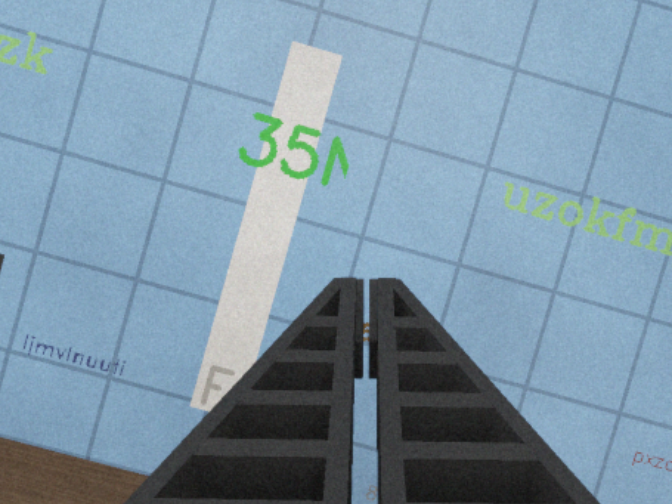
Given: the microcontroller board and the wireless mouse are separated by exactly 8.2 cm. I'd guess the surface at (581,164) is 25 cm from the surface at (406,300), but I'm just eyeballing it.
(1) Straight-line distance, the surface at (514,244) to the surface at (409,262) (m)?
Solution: Around 0.035 m
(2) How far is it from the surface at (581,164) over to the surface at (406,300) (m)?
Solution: Around 0.139 m
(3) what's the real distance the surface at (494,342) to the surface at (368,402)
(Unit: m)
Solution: Around 0.046 m
